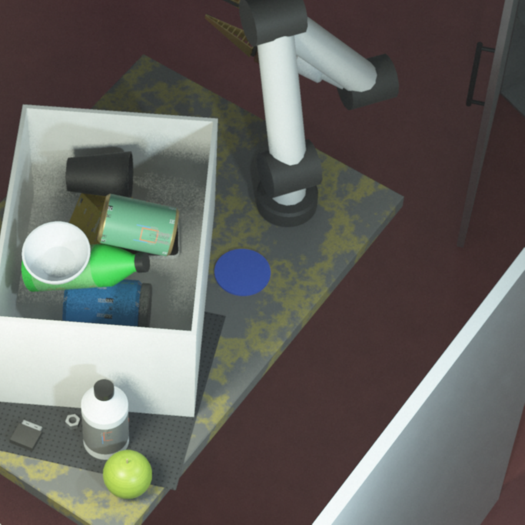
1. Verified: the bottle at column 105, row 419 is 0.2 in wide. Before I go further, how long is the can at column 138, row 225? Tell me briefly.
close to 0.4 ft
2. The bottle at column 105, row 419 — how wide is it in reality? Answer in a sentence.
Roughly 0.2 ft. The 0.2 in figure must have the wrong number or unit.
